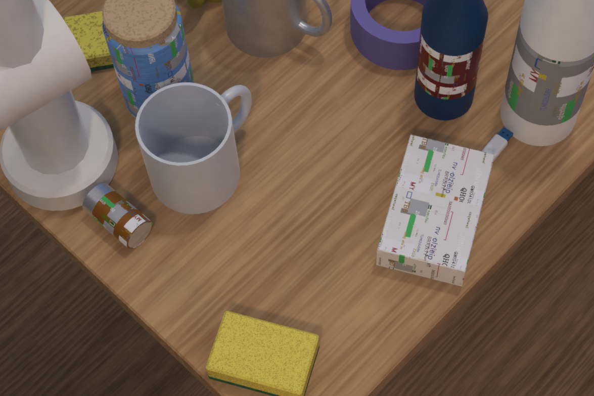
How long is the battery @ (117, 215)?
about 6.8 cm
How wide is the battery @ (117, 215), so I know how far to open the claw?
about 3.2 cm
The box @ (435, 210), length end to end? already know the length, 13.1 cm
13.1 cm
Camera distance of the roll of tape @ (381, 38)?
about 118.4 cm
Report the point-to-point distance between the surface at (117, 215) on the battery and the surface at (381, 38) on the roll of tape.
about 31.2 cm
